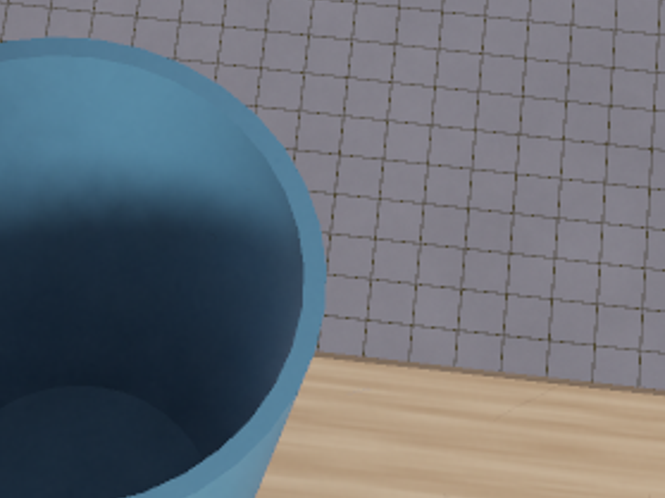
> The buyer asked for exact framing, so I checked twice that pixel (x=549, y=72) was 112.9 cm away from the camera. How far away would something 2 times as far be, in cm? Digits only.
225.8
